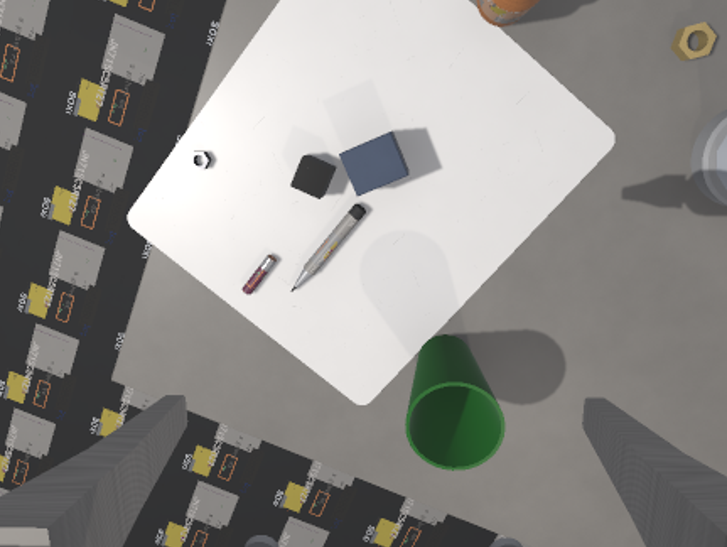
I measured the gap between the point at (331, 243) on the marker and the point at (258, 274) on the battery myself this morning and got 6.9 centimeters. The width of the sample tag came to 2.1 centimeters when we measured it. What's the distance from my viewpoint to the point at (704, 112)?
36.5 centimeters

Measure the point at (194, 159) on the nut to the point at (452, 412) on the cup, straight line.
29.5 centimeters

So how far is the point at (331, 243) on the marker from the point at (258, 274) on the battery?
6.9 centimeters

